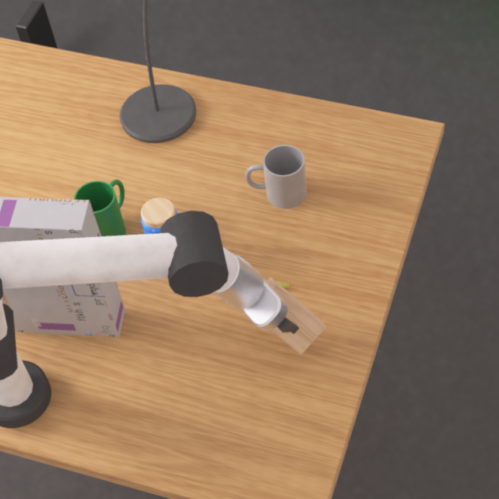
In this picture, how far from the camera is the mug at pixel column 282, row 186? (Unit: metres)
Around 2 metres.
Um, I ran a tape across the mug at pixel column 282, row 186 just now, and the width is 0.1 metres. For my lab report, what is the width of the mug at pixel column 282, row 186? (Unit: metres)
0.1 metres.
